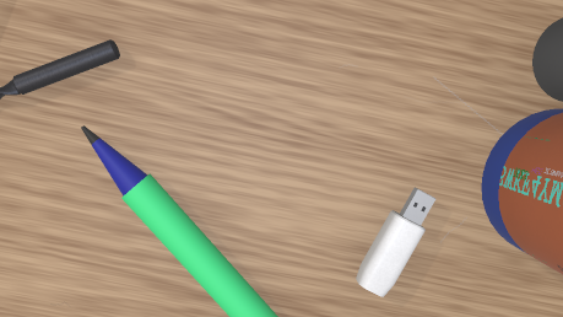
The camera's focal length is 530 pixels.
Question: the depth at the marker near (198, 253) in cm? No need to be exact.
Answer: 20 centimeters

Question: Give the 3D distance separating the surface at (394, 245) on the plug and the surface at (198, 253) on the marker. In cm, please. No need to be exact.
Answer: 7 centimeters

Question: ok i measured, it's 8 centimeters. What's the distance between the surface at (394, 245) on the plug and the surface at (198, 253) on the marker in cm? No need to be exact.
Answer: 8 centimeters

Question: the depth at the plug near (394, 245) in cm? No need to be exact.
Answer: 22 centimeters

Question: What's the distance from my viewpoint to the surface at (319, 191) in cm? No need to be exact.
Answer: 23 centimeters

